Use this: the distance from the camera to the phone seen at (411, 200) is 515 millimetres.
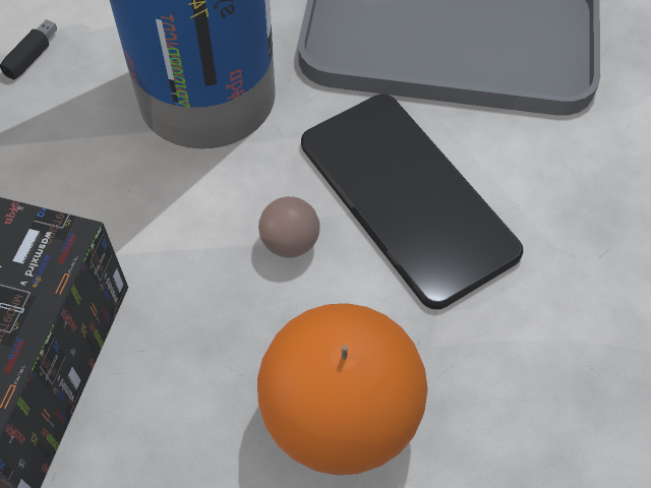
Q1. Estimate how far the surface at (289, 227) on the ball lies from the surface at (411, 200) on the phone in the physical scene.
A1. approx. 81 millimetres

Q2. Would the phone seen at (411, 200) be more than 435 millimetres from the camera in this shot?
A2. yes

